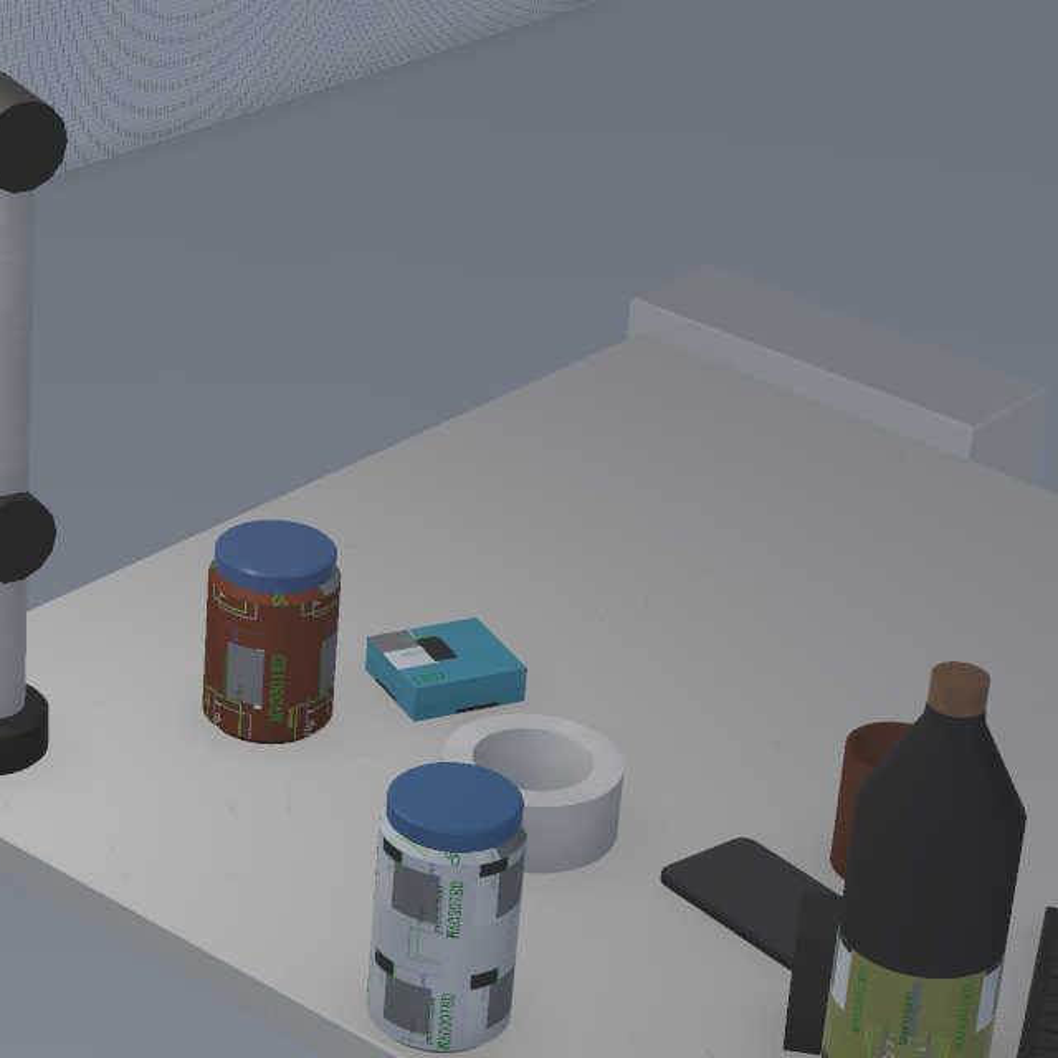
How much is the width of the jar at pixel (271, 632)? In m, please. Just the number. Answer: 0.08
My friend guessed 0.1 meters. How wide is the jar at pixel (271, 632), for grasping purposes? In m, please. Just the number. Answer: 0.08
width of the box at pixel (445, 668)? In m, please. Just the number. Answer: 0.09
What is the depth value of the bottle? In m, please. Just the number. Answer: 1.93
